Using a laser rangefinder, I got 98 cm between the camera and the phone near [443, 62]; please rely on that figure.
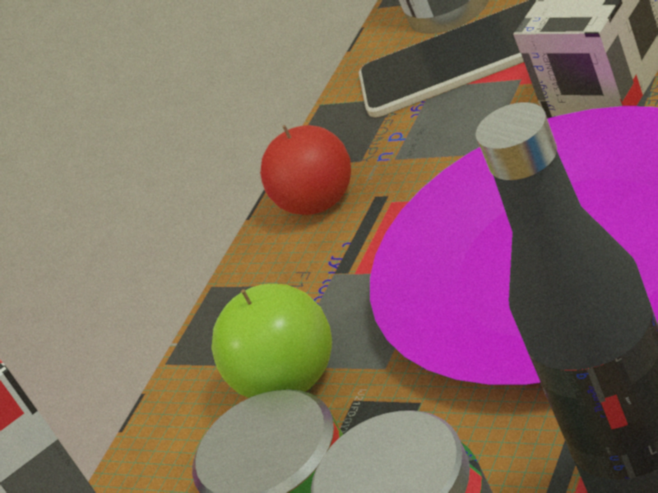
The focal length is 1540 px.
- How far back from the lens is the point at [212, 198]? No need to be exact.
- 242 cm
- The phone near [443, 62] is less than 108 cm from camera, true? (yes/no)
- Yes
